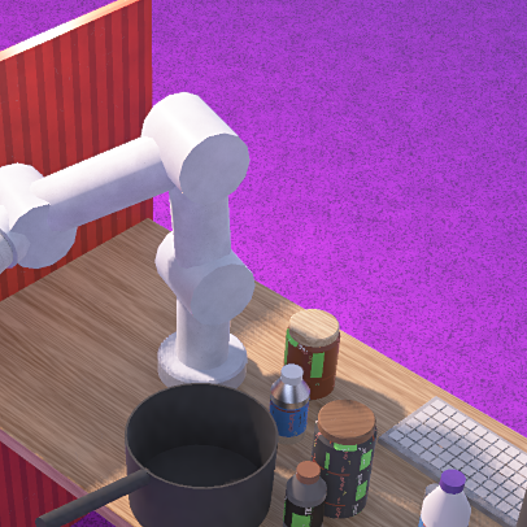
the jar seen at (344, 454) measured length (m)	0.16
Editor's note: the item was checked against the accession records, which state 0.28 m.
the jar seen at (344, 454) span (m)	0.28
